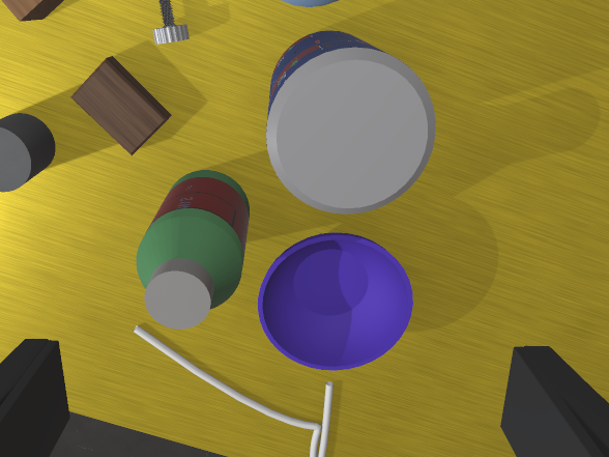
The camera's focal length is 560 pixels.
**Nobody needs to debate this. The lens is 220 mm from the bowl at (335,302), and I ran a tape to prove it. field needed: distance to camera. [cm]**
22 cm

